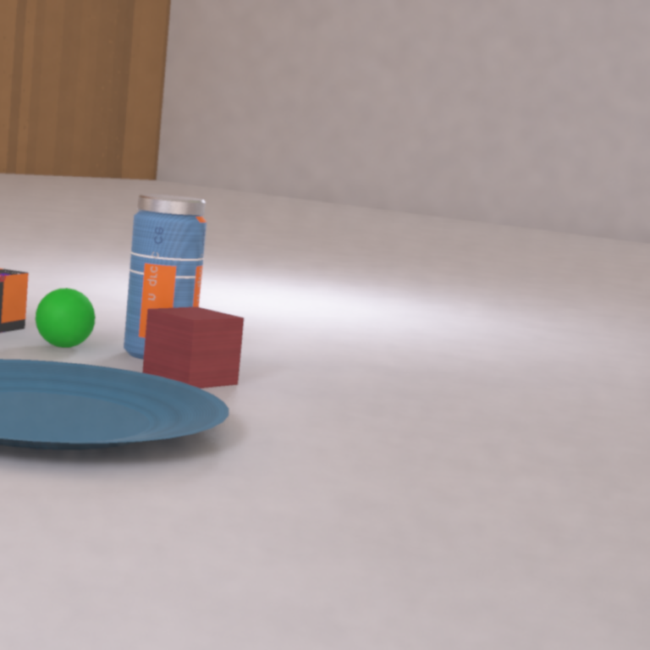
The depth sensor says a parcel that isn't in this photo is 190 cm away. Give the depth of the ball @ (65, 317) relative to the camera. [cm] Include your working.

True size ~ 5.5 cm
Opposite edges: (35, 317), (95, 317)
Size in pixels = 95 - 35 = 60 px
Focal length ~ 1280 px
Depth = focal length * true size / size in pixels = 1280 * 5.5 / 60 = 117.3 cm
